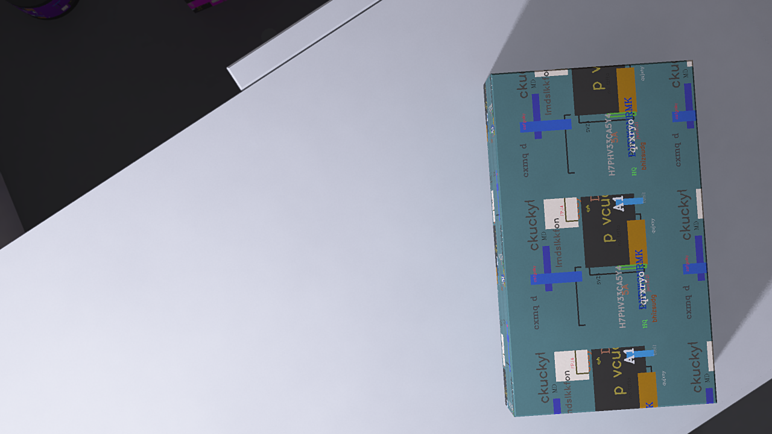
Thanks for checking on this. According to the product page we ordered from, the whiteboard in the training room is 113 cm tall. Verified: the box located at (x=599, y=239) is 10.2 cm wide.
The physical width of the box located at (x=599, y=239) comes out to 10.2 cm.
